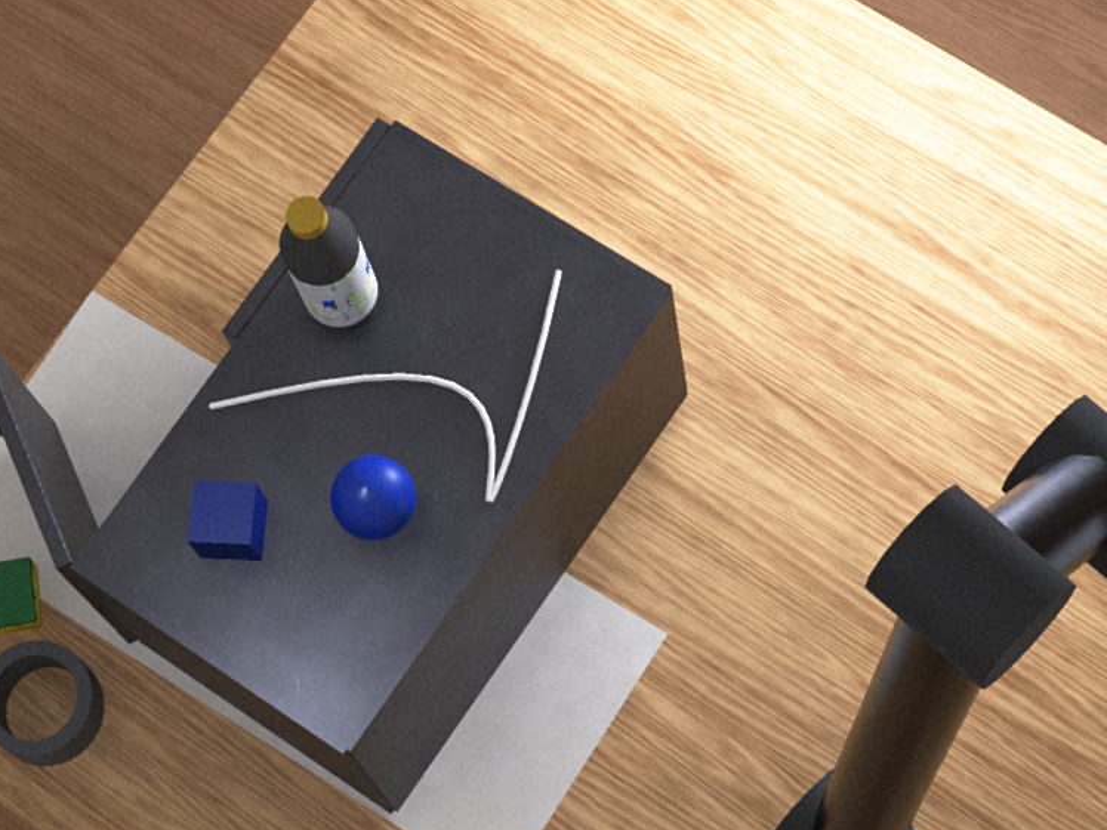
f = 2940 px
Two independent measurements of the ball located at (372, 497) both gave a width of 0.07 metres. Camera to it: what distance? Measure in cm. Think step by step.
Real size = 7.0 cm (from the question)
Opposite edges: (330, 497), (415, 497)
Apparent size = 415 - 330 = 85 px
Depth = focal length · real size / apparent size = 2940 · 7.0 / 85 = 242.1 cm
